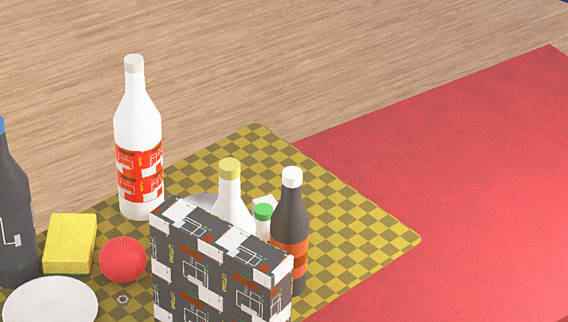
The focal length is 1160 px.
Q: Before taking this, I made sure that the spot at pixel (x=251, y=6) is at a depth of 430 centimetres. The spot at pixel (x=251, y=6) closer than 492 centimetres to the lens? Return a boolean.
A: True
